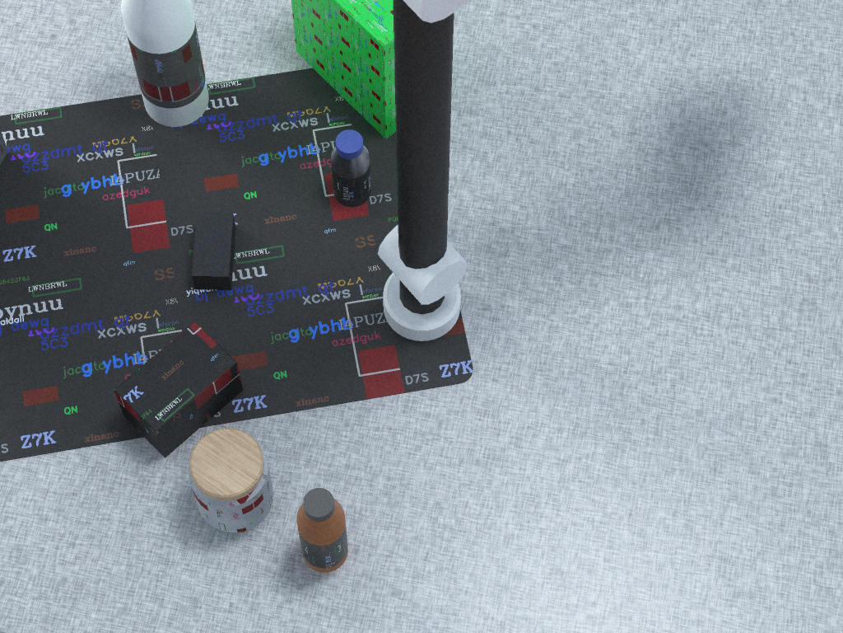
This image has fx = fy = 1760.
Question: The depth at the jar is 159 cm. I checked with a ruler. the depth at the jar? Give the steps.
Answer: Distance from the camera = 159.0 cm (your figure)
There's nothing to calculate: the depth is 159.0 cm.
